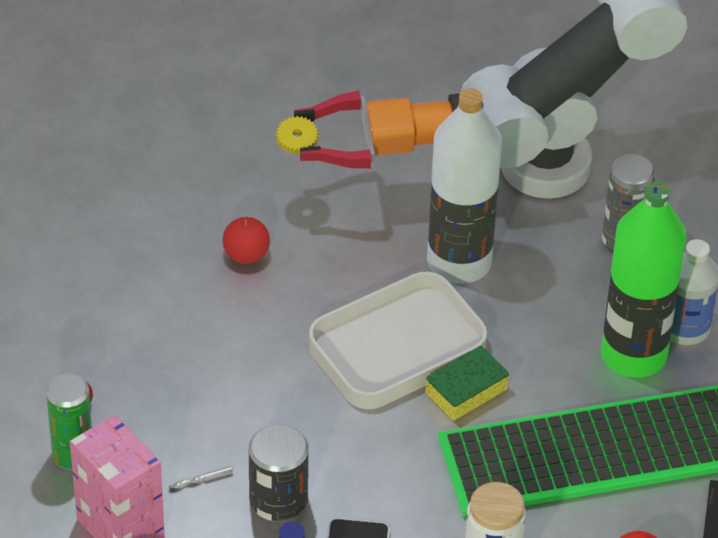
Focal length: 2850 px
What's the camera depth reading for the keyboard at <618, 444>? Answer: Approx. 3.63 meters
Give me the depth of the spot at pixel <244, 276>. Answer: Approx. 3.83 meters
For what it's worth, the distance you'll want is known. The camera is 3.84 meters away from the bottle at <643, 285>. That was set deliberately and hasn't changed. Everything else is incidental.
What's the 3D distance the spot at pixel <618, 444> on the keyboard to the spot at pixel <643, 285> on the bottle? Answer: Approx. 0.22 meters
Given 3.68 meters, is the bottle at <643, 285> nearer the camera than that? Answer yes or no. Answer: No
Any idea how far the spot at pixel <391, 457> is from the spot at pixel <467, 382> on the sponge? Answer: Approx. 0.15 meters
